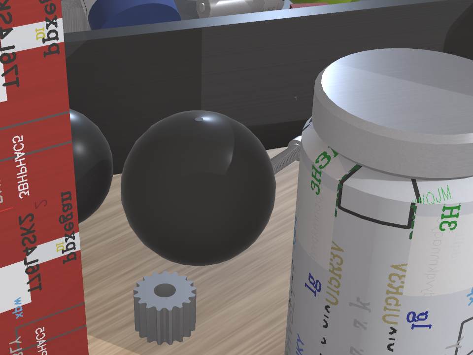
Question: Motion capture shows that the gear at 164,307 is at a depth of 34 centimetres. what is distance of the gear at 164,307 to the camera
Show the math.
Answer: Distance from the camera = 34.0 cm (your figure)
So the depth is 34.0 cm.
